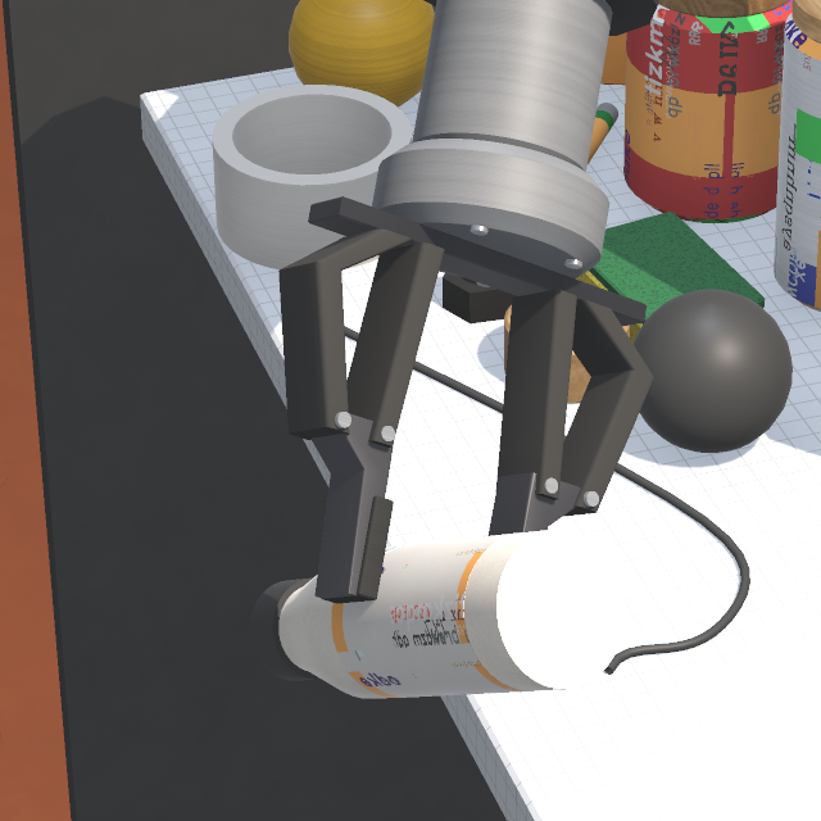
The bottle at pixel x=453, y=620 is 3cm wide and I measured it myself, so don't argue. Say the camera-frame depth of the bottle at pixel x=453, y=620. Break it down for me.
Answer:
Physical size ≈ 3.0 cm (from the question)
Edge pixels: (429, 542), (444, 694)
Size in pixels = √((444 − 429)² + (694 − 542)²) = 153 px
Focal length ≈ 3810 px
Distance = focal length × physical size / size in pixels = 3810 × 3.0 / 153 = 74.7 cm
